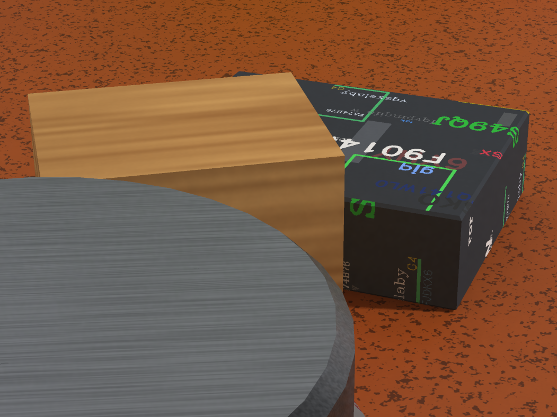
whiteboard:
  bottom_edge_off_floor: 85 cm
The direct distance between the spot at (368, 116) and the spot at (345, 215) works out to 5.3 cm.
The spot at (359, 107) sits 38.6 cm from the camera.
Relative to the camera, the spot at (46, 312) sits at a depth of 14.9 cm.
